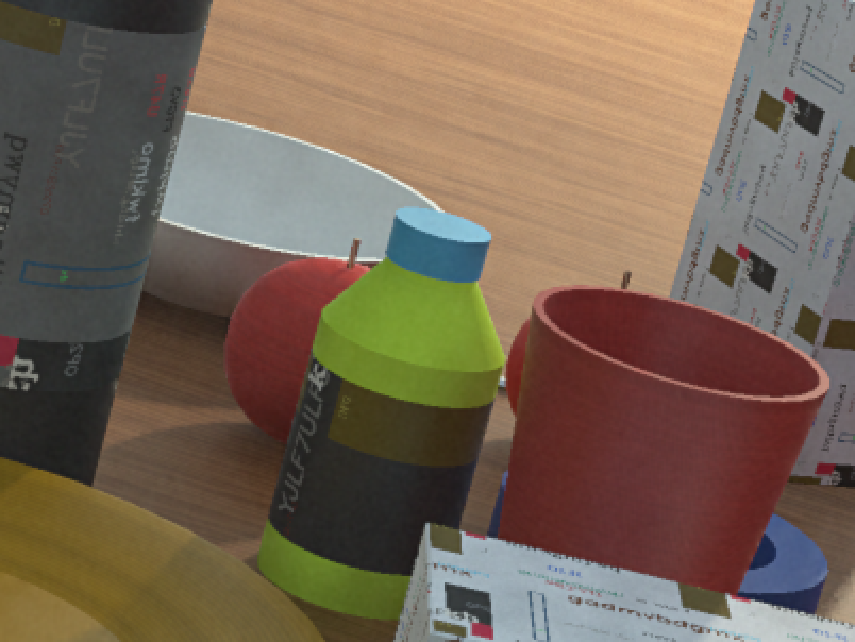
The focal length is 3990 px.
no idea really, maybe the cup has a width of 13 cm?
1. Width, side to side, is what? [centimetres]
8.3 cm.
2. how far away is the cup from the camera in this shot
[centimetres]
114.1 cm.
